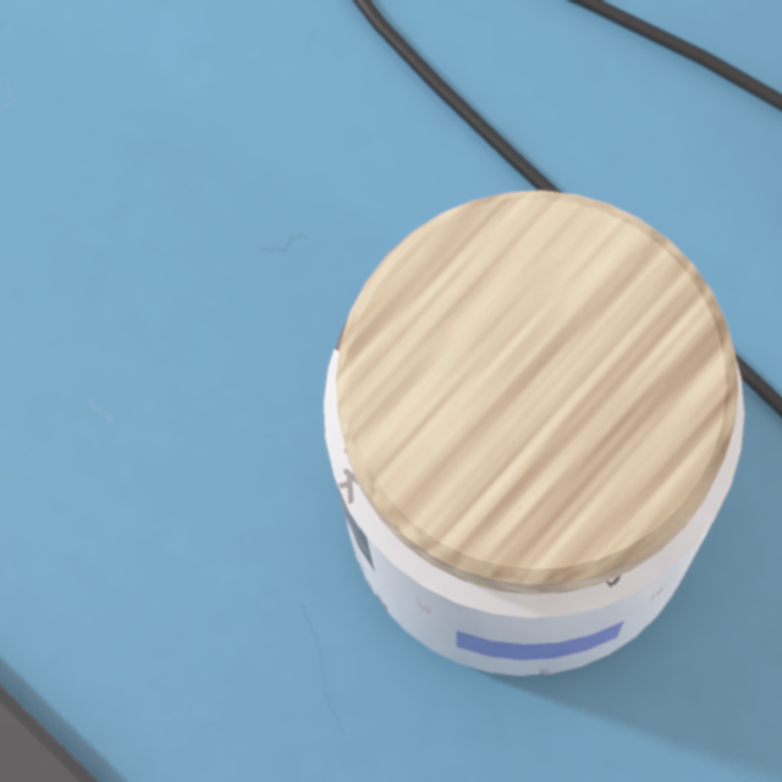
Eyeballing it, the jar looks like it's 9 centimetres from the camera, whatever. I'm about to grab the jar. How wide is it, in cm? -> 6.5
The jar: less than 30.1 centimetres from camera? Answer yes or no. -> No.
